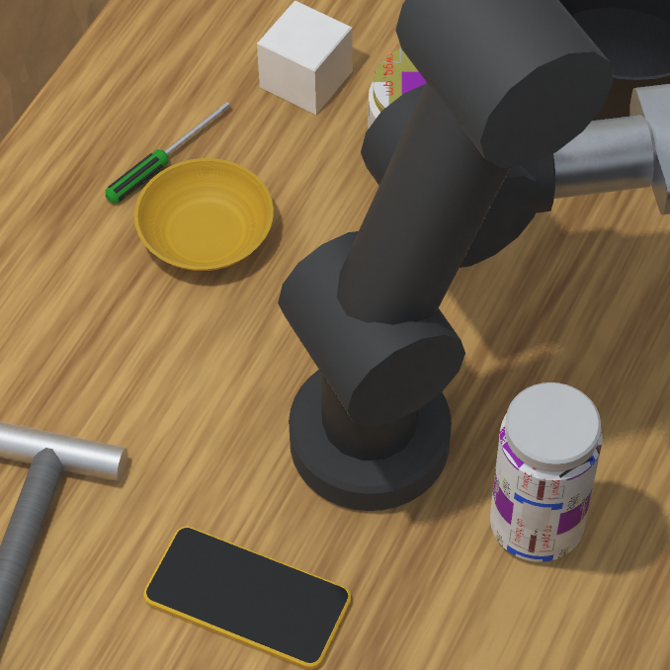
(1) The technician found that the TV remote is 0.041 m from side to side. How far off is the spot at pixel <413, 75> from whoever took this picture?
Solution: approximately 1.578 m
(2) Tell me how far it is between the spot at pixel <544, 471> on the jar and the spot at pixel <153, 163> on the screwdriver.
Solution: approximately 0.487 m
